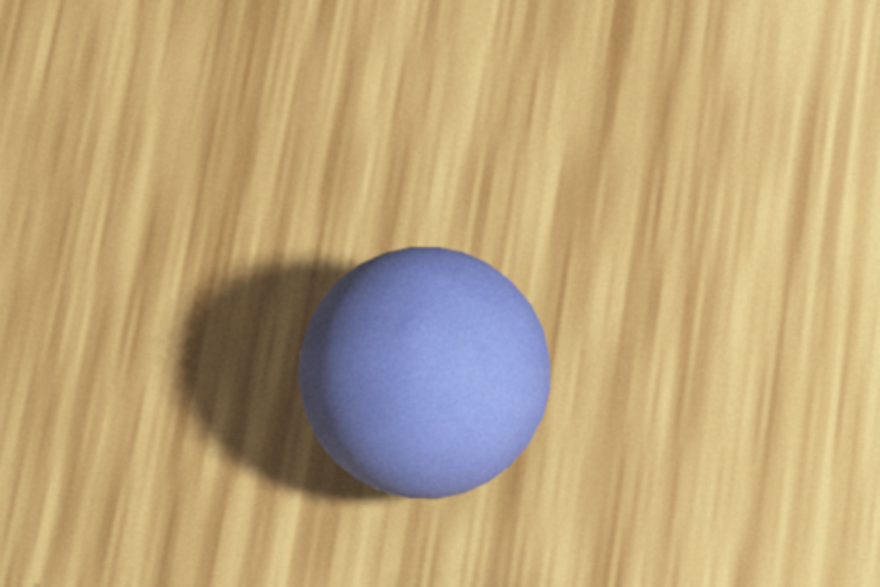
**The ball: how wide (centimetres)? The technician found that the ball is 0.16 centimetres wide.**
Roughly 5.6 centimetres. The 0.16 centimetres figure must have the wrong number or unit.

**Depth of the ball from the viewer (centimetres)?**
74.1 centimetres

